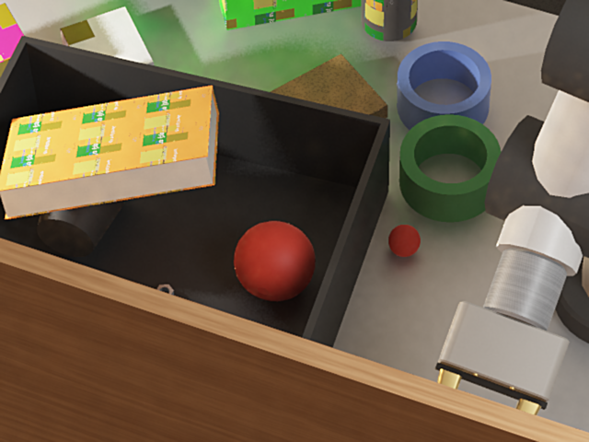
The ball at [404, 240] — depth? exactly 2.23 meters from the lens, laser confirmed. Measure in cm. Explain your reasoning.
Distance = 223.0 cm (from the question)
There's nothing to calculate: the depth is 223.0 cm.
